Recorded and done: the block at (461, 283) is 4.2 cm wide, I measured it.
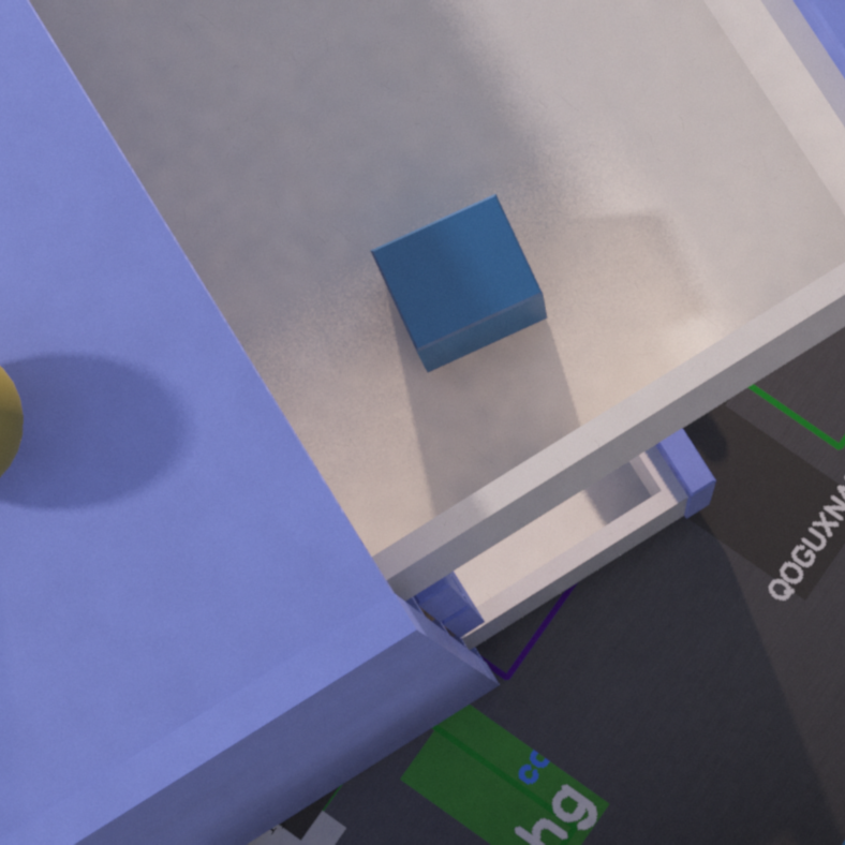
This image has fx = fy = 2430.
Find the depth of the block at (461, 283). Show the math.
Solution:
Physical size = 4.2 cm (from the question)
Opposite edges: (399, 311), (524, 254)
Size in pixels = √((524 − 399)² + (311 − 254)²) = 137 px
Depth = focal length × physical size / size in pixels = 2430 × 4.2 / 137 = 74.5 cm
